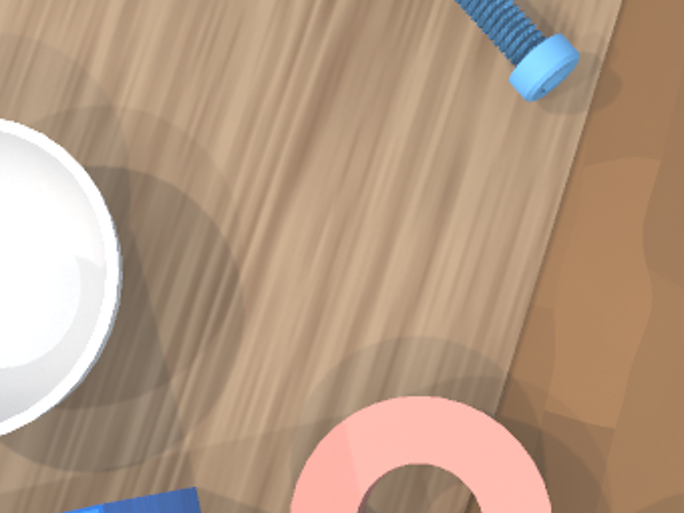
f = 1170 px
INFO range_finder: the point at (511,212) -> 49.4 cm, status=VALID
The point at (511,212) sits 49.4 cm from the camera.
